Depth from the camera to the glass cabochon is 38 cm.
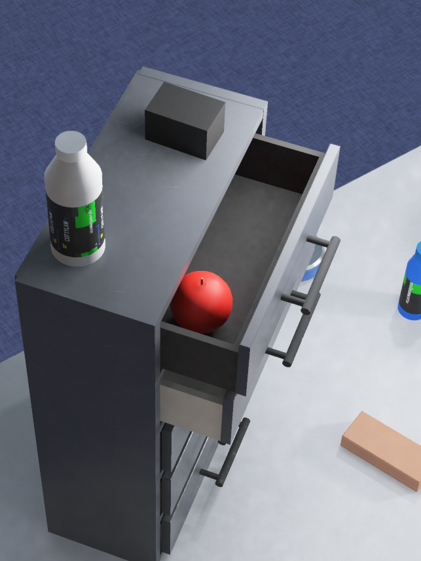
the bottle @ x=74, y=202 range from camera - 135 cm
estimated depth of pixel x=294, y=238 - 148 cm
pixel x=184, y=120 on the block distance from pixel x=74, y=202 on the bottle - 21 cm
